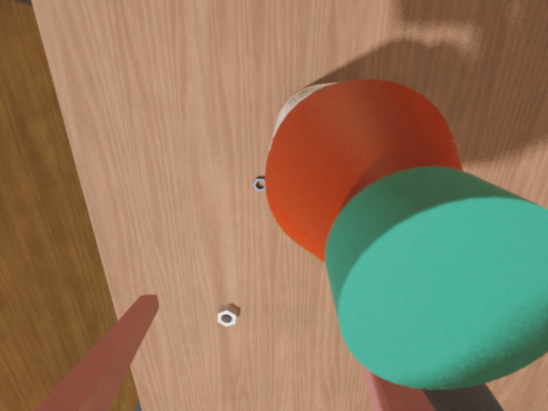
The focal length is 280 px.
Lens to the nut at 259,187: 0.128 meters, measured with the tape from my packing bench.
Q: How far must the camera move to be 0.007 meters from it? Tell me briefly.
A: That would be 0.121 meters.
